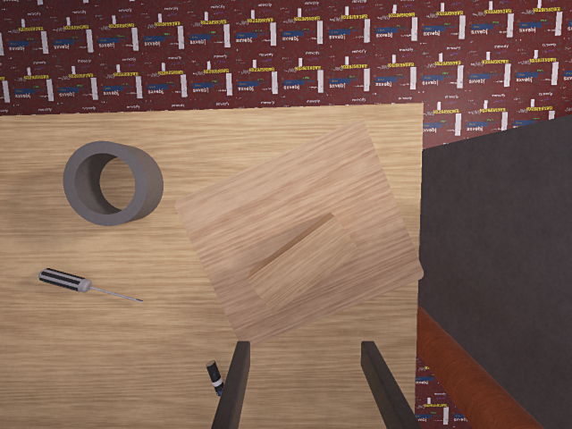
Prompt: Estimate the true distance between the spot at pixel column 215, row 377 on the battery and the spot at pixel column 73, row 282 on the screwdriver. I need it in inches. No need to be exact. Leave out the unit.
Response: 10

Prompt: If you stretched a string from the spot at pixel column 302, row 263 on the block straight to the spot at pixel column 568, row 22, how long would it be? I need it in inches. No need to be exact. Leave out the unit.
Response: 67

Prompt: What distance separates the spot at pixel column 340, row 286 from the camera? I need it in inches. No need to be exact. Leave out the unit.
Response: 17

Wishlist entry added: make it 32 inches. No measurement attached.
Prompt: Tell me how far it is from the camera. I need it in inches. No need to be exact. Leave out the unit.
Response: 17

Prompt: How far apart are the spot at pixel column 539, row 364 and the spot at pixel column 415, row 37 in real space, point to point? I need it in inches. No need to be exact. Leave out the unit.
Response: 49

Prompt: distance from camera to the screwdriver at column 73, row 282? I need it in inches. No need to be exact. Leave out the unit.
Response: 16

